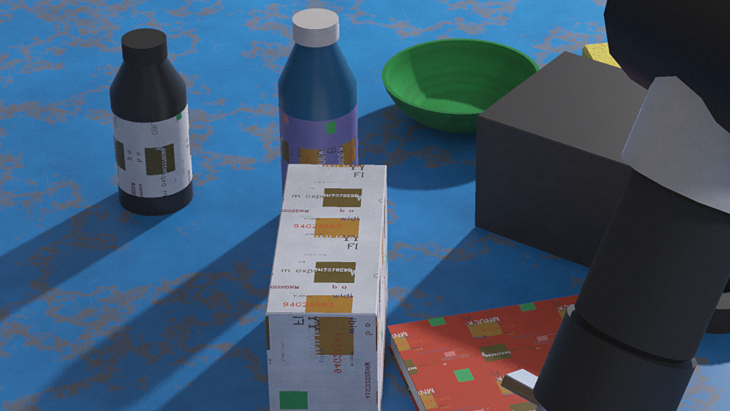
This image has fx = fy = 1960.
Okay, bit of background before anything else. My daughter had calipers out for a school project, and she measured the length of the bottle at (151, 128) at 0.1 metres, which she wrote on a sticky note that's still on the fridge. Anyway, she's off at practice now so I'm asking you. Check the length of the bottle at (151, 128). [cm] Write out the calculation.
Physical size ~ 10.0 cm (as stated)
There's nothing to calculate: the length is 10.0 cm.
